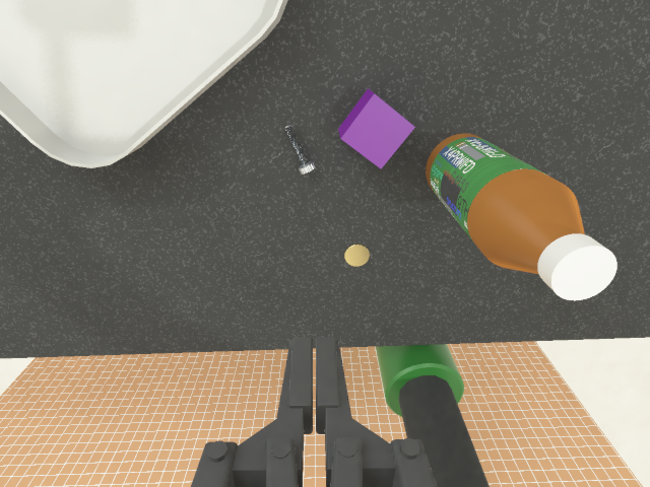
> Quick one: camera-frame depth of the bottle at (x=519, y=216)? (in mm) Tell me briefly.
It's 212mm away.
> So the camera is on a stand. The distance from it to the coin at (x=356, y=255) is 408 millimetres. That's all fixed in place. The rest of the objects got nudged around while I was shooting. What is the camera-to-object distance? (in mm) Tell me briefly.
408mm, as you mentioned.
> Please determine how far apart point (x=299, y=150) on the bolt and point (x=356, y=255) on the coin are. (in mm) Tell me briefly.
125mm
